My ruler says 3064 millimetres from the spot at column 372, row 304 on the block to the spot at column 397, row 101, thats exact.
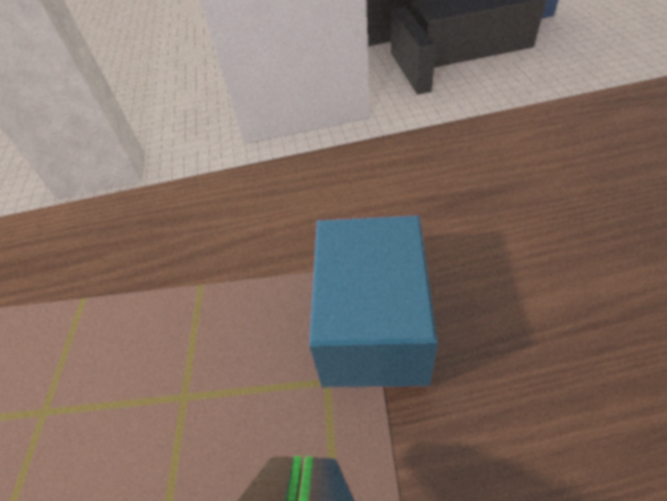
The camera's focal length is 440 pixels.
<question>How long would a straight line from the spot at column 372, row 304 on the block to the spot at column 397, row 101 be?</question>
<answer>3064 millimetres</answer>
